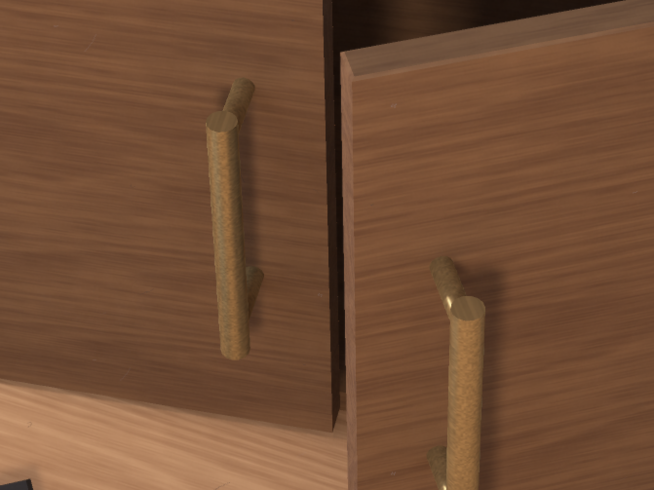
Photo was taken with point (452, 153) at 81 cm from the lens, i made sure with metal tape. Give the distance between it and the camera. 81 cm
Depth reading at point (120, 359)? 103 cm
